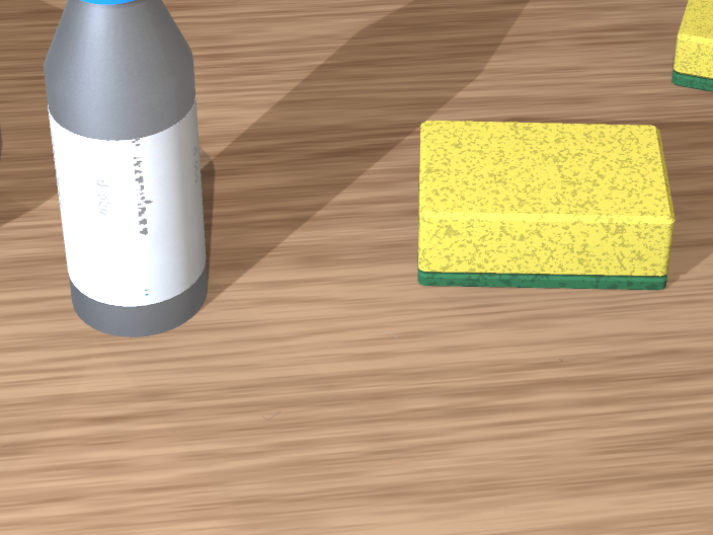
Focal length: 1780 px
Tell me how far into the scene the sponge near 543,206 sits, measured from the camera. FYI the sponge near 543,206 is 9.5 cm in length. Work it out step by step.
True size = 9.5 cm (from the question)
Endpoints: (418, 202), (672, 207)
Size in pixels = sqrt((672 - 418)^2 + (207 - 202)^2) = 254 px
Depth = focal length * true size / size in pixels = 1780 * 9.5 / 254 = 66.6 cm
